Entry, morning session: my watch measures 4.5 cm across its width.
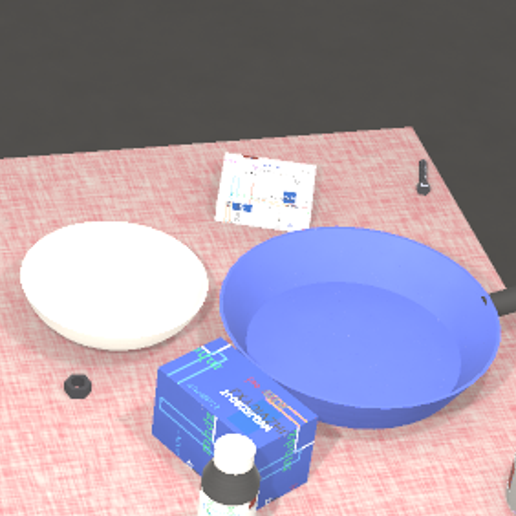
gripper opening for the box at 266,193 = 8 cm
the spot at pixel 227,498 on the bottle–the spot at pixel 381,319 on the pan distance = 34 cm
